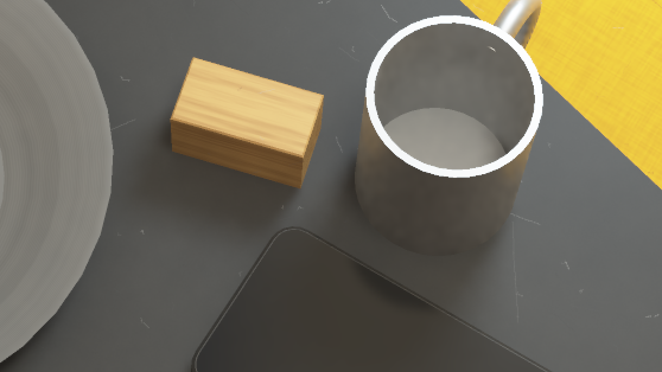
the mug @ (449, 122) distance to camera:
94.4 centimeters
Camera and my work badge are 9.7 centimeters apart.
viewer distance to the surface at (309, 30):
96.1 centimeters
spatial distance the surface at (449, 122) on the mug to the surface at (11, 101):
17.8 centimeters
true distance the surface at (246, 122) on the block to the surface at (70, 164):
7.2 centimeters
